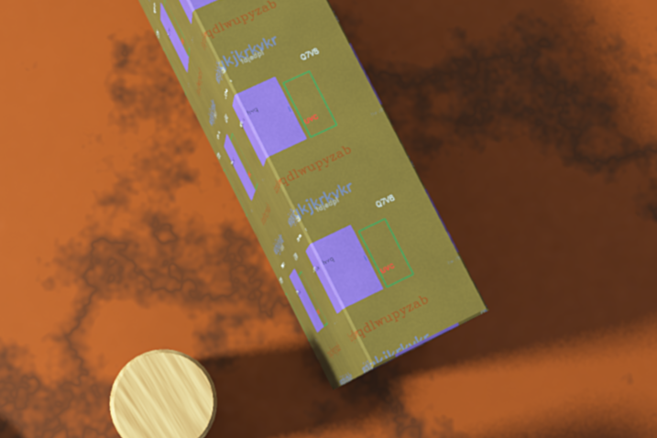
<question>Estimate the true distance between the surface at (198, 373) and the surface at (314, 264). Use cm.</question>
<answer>roughly 5 cm</answer>
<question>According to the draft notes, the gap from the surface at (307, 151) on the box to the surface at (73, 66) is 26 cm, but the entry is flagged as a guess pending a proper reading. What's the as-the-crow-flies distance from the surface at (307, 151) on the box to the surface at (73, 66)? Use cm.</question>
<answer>roughly 13 cm</answer>
